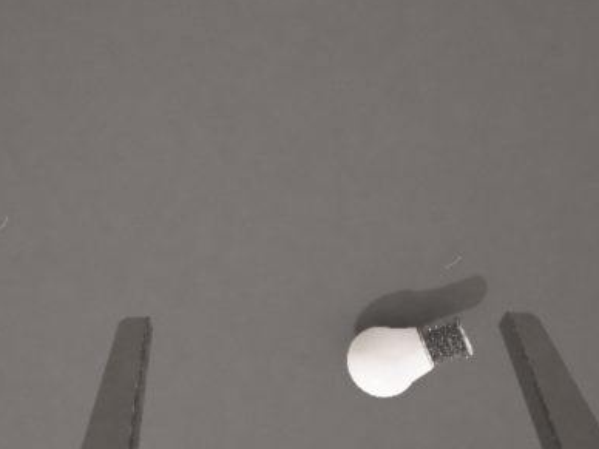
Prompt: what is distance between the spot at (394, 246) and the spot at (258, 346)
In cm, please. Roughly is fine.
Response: ~8 cm

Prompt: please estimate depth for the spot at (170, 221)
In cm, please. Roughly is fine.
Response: ~20 cm

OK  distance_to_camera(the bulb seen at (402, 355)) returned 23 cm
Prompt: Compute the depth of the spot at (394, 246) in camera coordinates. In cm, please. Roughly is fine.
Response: ~22 cm

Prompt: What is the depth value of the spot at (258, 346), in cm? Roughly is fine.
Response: ~25 cm

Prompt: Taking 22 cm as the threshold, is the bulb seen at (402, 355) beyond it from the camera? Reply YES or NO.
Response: YES

